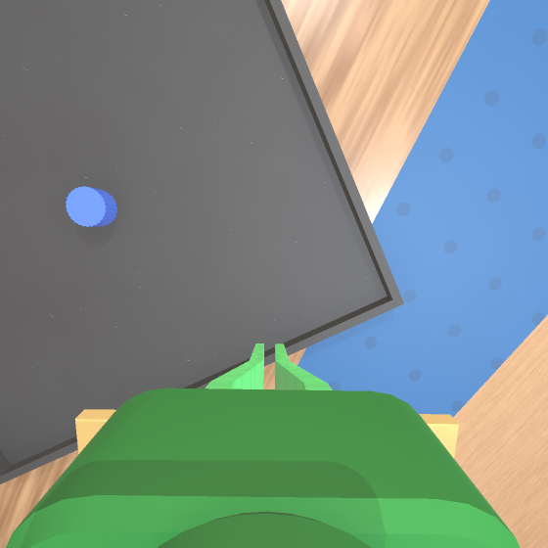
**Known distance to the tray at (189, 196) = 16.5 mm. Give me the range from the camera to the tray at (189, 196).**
That 16.5 mm doesn't fit this picture. I'd estimate 16.5 centimeters.

